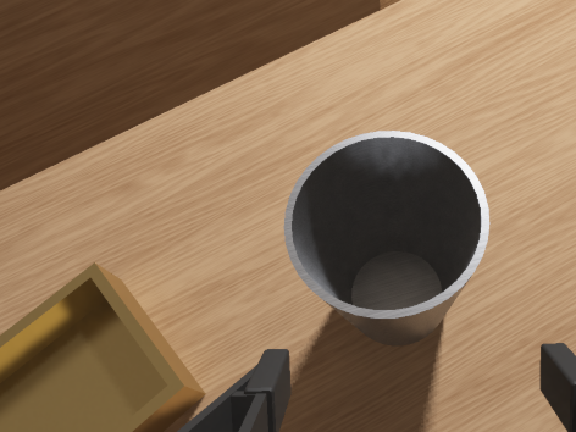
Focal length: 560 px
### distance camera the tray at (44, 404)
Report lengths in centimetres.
32 centimeters.

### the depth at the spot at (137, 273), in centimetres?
Looks like 34.5 centimeters.

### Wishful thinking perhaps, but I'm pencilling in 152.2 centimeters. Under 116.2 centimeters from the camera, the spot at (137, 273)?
yes

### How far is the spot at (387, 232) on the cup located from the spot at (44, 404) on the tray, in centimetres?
Roughly 20.3 centimeters in a straight line.

